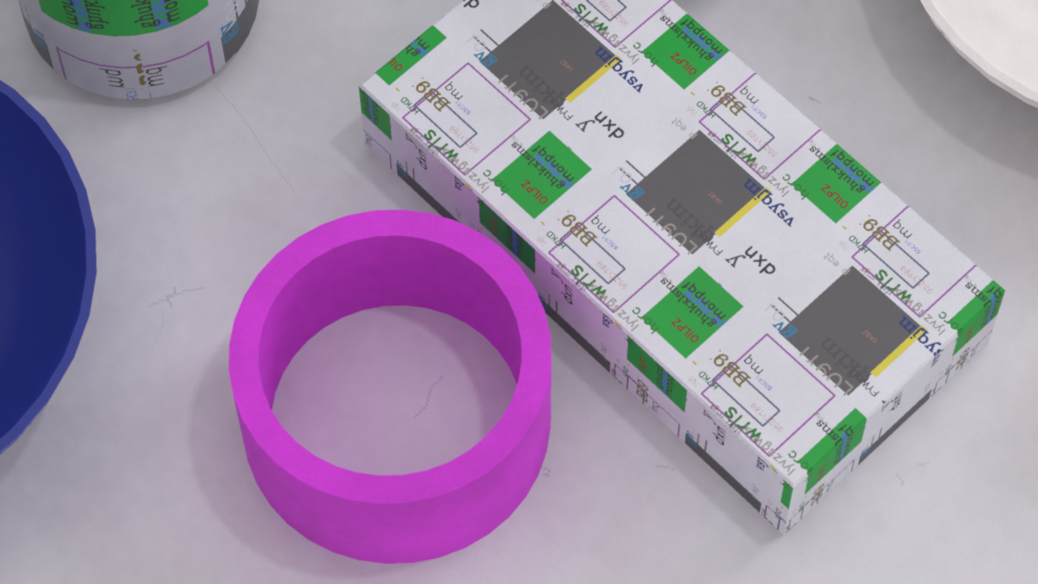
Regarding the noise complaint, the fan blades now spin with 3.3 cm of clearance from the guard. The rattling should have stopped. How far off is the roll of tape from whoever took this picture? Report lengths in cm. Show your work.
Actual span ≈ 9.1 cm
Edge pixels: (232, 386), (551, 386)
Span in pixels = 551 − 232 = 319 px
Focal length ≈ 3070 px
Depth = focal length × actual span / span in pixels = 3070 × 9.1 / 319 = 87.6 cm
